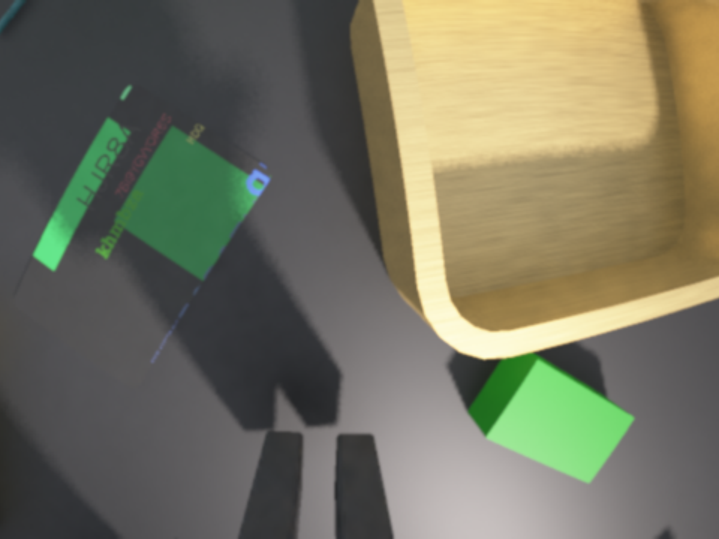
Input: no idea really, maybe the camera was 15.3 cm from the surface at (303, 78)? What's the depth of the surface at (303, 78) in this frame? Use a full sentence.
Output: The camera is separated from the surface at (303, 78) by 13.7 cm.
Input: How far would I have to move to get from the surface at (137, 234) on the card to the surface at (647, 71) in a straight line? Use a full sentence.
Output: The segment joining the surface at (137, 234) on the card and the surface at (647, 71) has a length of 19 cm.
